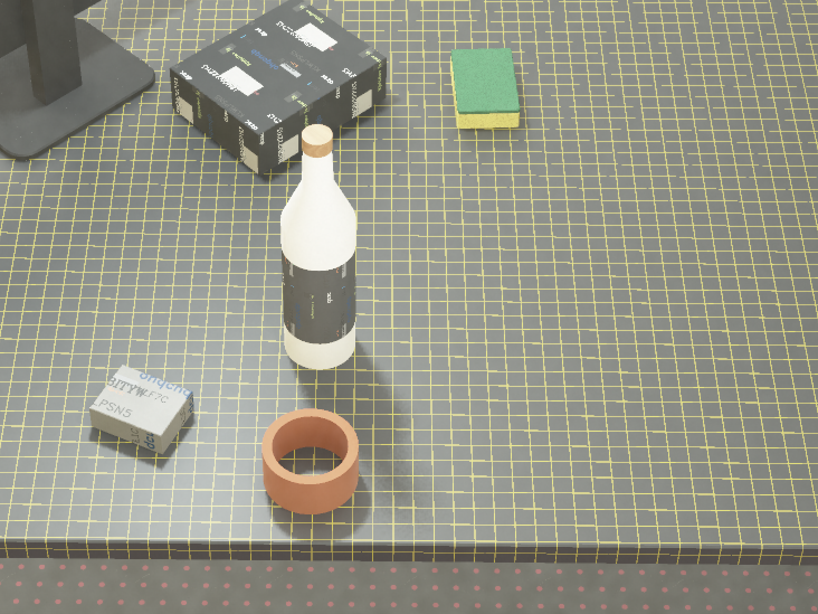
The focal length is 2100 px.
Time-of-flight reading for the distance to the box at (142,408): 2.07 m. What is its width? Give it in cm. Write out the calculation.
Distance from the camera ≈ 207.0 cm (from the question)
Edges: (100, 392), (182, 425)
Size in pixels = √((182 - 100)² + (425 - 392)²) = 88 px
Real size = distance from the camera × size in pixels / focal length = 207.0 × 88 / 2100 = 8.7 cm
